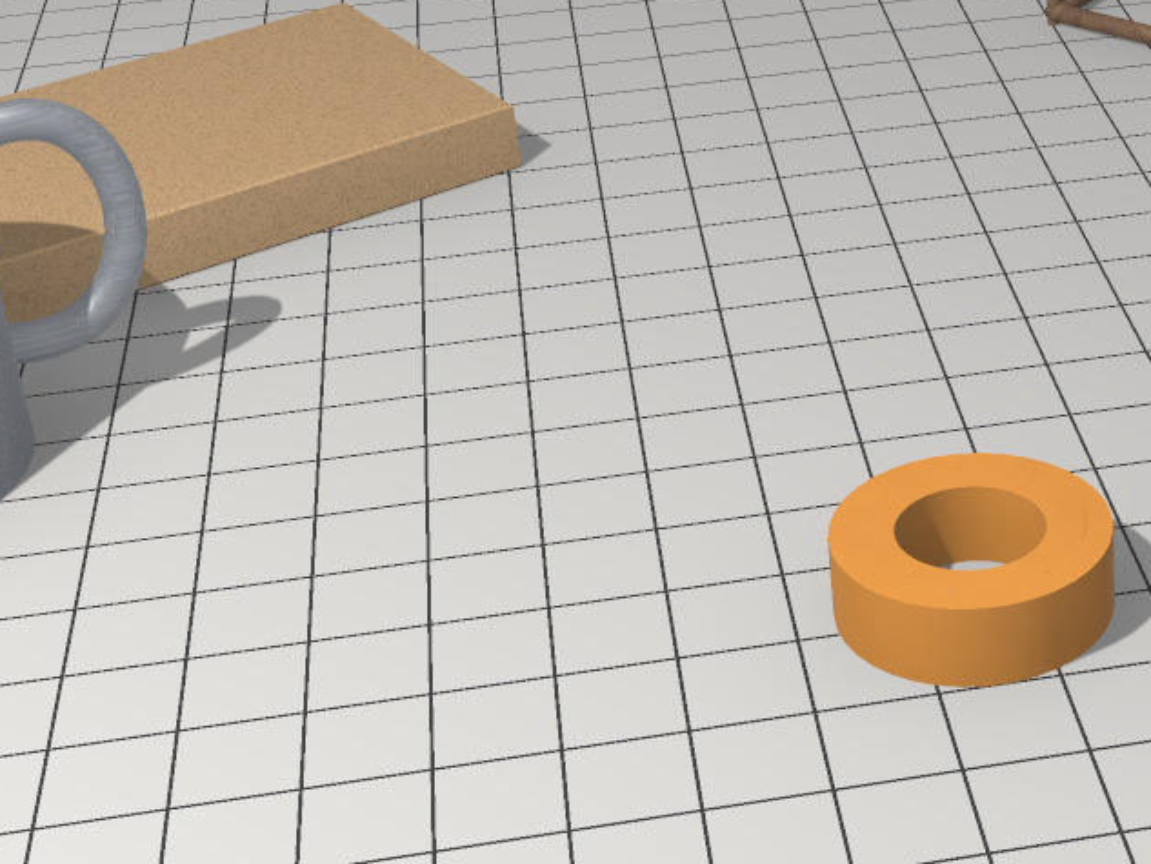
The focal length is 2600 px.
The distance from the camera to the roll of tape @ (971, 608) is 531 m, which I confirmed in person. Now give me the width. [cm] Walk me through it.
531 m can't be right, so I'll go by the picture.
Distance from the camera ≈ 53.1 cm
Edge pixels: (830, 570), (1113, 570)
Size in the image = 1113 - 830 = 283 px
True size = distance from the camera * size in the image / focal length = 53.1 * 283 / 2600 = 5.8 cm
